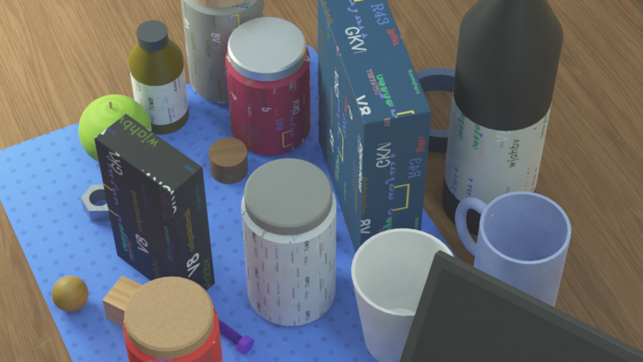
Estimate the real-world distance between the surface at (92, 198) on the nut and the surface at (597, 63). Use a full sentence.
The segment joining the surface at (92, 198) on the nut and the surface at (597, 63) has a length of 55.1 centimeters.
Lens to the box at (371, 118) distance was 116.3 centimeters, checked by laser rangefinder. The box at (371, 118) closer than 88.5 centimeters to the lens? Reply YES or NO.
NO.
